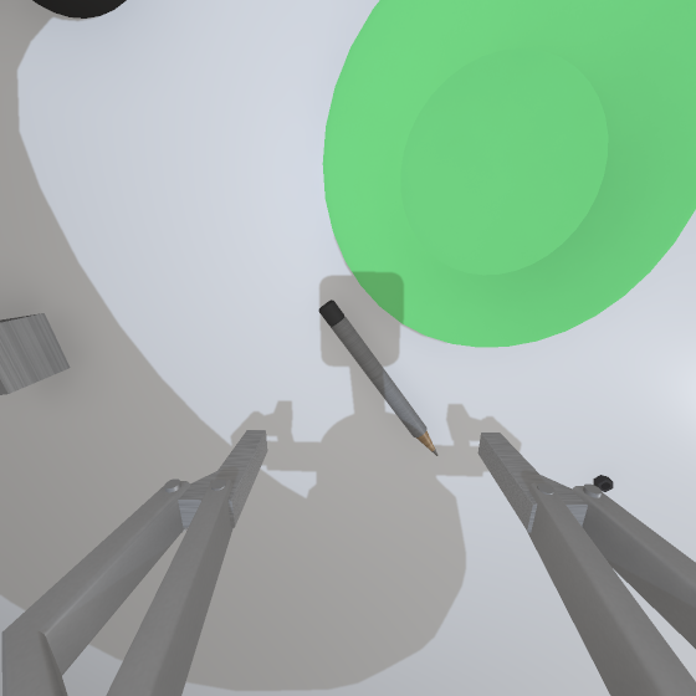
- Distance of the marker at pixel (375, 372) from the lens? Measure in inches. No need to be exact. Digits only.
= 7
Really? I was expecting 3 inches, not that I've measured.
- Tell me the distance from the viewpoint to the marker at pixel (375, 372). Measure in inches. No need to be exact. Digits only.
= 7
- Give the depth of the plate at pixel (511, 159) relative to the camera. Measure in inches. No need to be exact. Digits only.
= 6
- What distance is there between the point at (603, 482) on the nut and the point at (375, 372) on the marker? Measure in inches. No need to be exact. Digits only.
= 7
